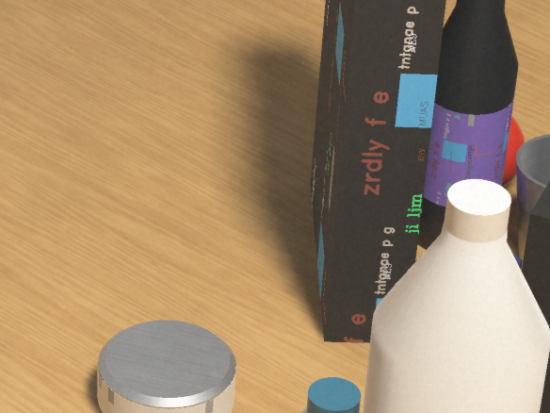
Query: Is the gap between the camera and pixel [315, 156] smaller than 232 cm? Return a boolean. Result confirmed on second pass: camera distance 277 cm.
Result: false
